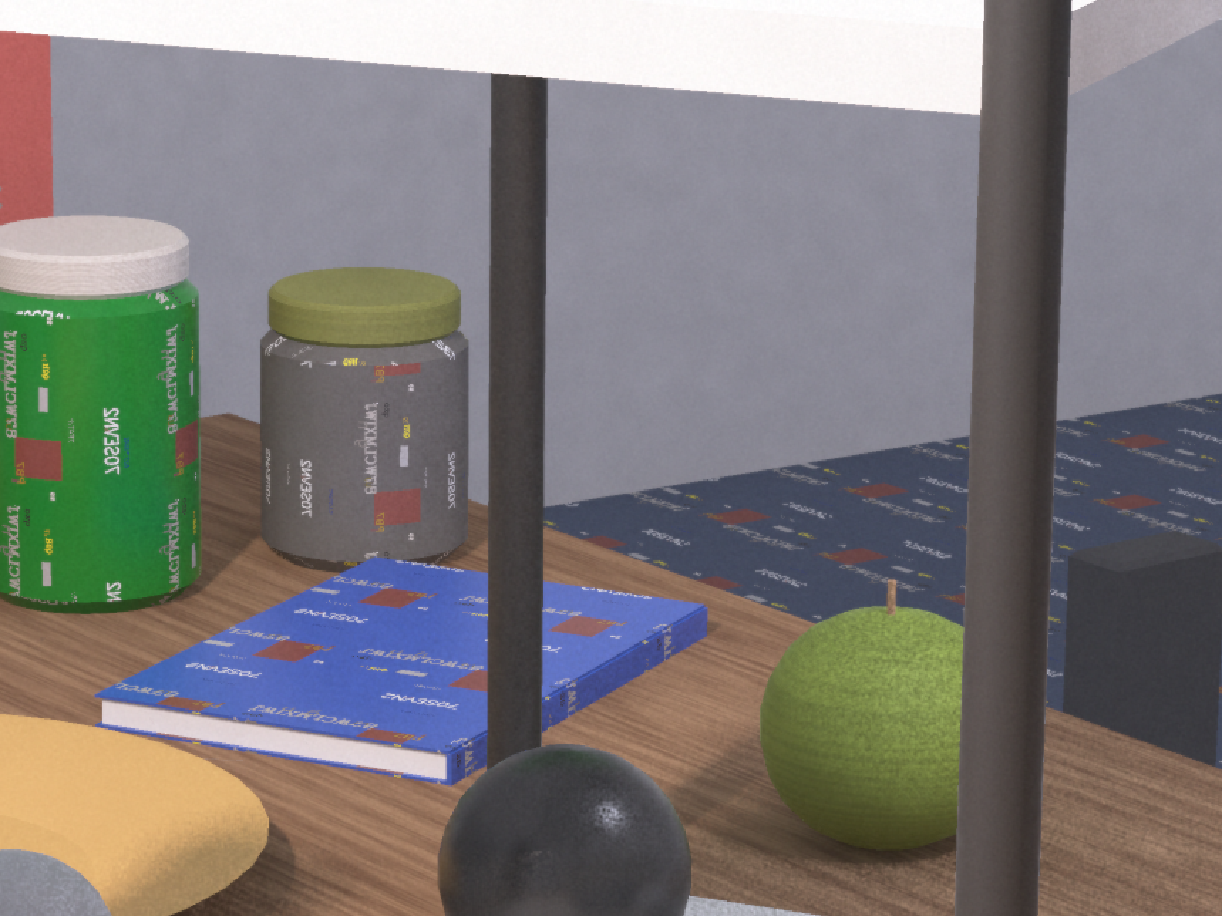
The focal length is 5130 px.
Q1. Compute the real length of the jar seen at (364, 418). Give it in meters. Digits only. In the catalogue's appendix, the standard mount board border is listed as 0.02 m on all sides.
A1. 0.11

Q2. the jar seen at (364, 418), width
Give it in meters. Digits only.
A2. 0.07

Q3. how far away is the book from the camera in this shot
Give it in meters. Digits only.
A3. 1.65

